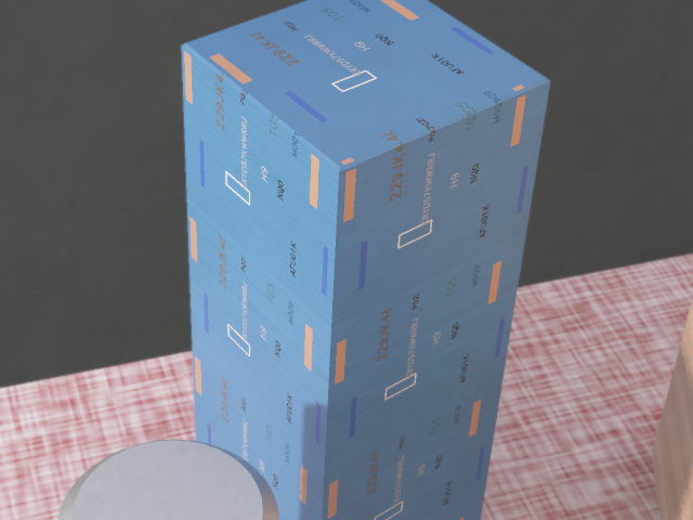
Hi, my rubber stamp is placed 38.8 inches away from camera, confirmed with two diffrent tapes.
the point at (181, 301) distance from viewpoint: 40.3 inches
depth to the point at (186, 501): 13.5 inches
